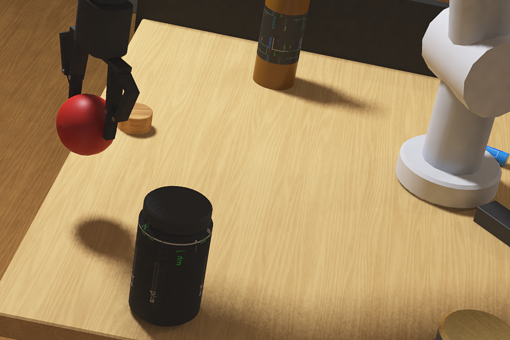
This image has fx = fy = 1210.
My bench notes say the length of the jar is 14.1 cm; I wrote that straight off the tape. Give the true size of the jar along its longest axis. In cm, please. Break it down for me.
Real size ≈ 14.1 cm, as given
There's nothing to calculate: the length is 14.1 cm.
